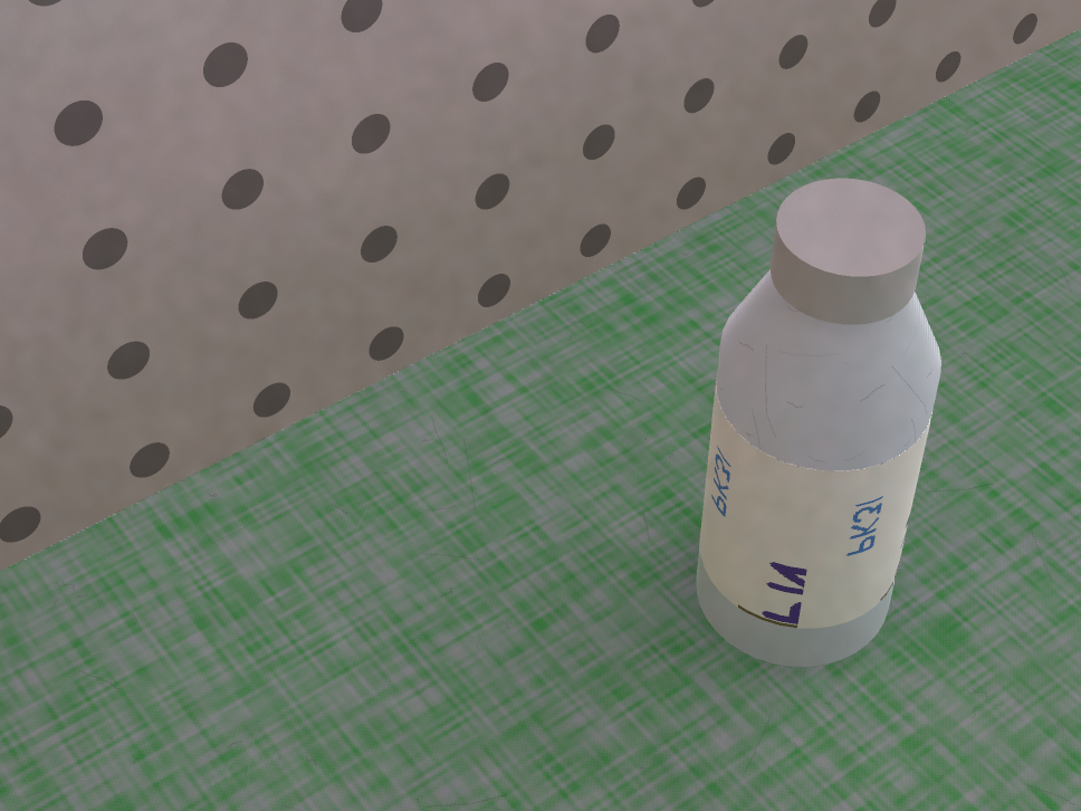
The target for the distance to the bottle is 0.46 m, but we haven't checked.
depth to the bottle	0.39 m
